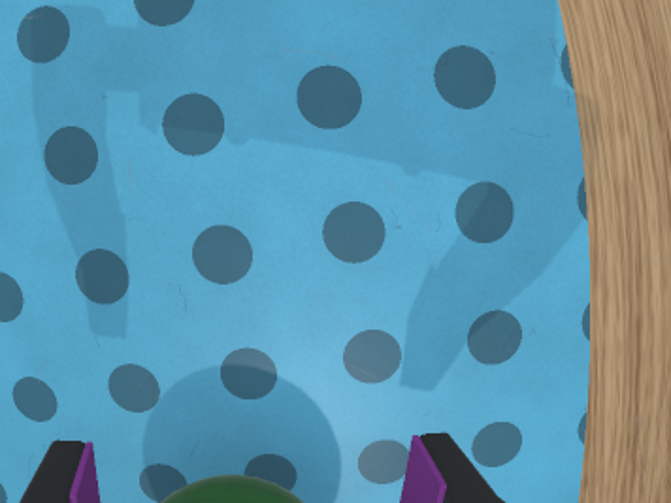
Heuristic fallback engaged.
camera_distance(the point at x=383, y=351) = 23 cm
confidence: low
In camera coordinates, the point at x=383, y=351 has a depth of 15 cm.
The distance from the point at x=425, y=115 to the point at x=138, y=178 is 7 cm.
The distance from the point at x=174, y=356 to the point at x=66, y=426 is 4 cm.
